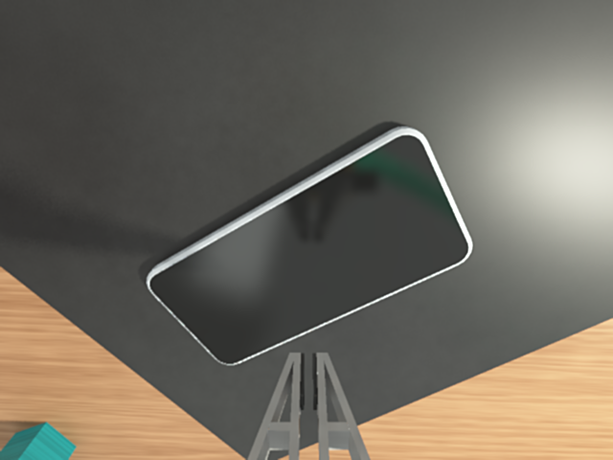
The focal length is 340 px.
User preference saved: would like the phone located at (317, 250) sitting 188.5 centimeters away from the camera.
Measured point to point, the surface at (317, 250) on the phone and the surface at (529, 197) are 9.7 centimeters apart.
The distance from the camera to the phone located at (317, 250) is 15.5 centimeters.
